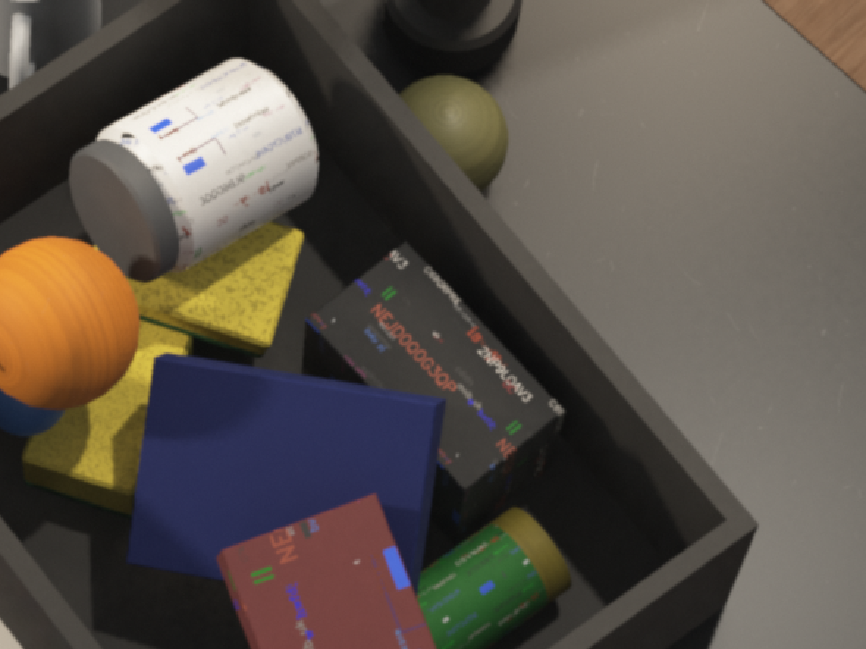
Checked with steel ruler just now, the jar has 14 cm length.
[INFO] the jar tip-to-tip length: 14 cm
